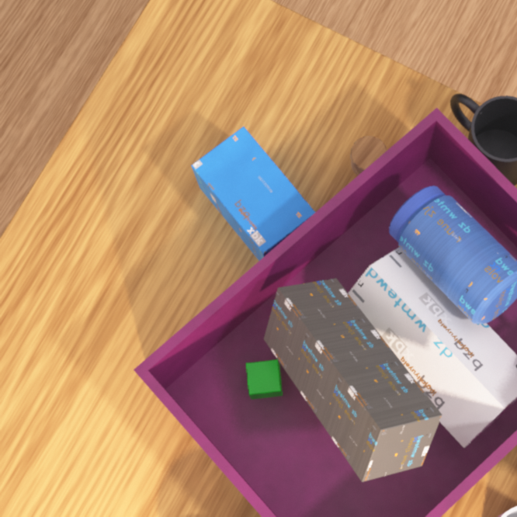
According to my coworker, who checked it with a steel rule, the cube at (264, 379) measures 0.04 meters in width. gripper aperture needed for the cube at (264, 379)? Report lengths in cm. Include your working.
Physical span ~ 4.0 cm (as stated)
There's nothing to calculate: the width is 4.0 cm.
